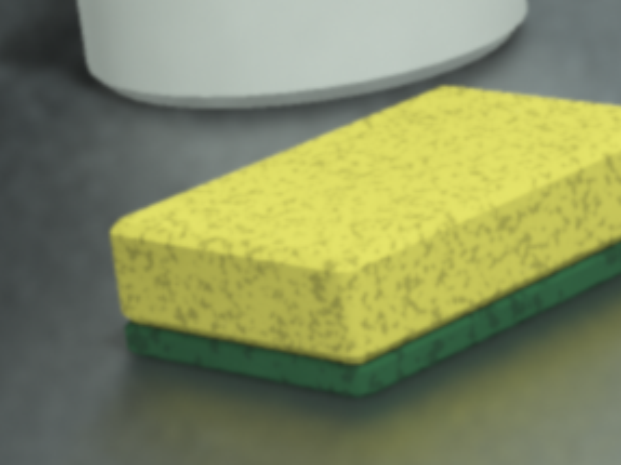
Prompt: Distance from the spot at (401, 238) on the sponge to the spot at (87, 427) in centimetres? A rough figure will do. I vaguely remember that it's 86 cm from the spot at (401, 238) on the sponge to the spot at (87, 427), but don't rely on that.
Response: About 7 cm

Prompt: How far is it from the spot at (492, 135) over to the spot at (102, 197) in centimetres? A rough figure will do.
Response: About 12 cm

